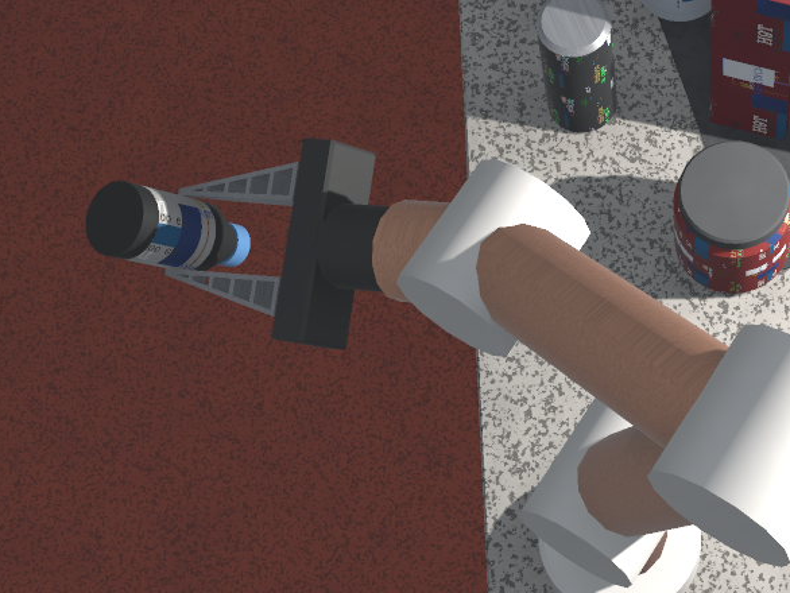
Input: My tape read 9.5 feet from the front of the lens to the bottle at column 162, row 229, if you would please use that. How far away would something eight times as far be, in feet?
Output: 76 feet.
